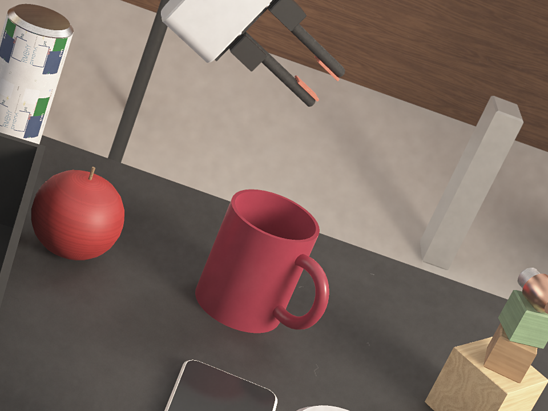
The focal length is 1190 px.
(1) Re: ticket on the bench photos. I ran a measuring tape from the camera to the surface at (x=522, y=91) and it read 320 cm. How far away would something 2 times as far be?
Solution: That would be 640 cm.
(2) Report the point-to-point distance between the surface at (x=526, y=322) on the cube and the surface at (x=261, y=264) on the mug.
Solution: 18.1 cm
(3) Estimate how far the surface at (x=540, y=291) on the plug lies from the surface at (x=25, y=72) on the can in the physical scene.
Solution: It comes to 39.3 cm.
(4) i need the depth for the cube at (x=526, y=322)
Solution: 79.3 cm from the camera.
